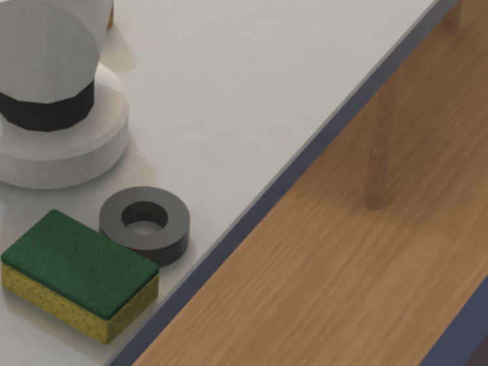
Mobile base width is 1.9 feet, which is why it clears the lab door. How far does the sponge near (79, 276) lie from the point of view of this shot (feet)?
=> 4.7 feet.
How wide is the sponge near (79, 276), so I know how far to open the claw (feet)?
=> 0.2 feet.
